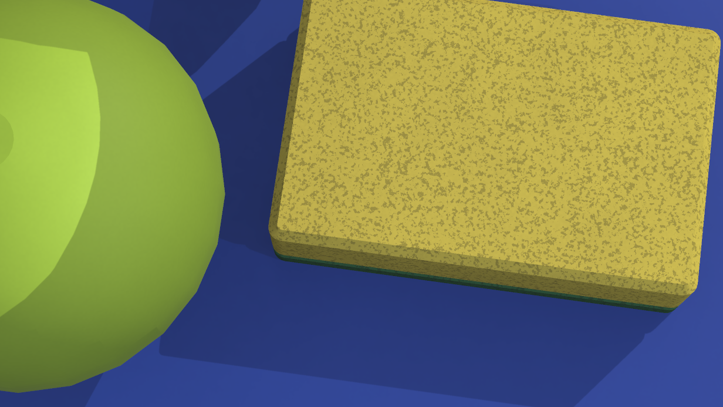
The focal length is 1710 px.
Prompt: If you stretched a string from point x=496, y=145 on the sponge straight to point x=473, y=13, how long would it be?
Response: around 1.2 inches

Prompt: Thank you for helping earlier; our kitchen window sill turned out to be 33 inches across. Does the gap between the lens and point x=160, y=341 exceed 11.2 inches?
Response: yes

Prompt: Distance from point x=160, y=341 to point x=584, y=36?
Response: around 4.6 inches

